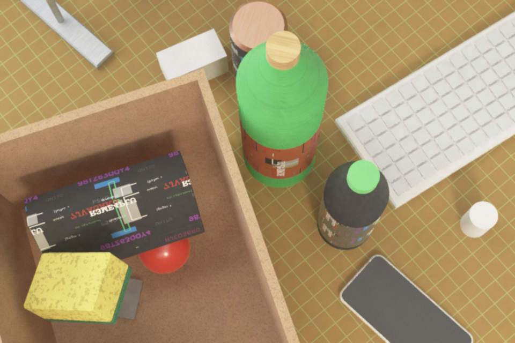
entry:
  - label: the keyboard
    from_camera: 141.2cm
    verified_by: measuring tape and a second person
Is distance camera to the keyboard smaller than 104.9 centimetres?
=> no
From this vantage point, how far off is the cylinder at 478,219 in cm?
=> 131.6
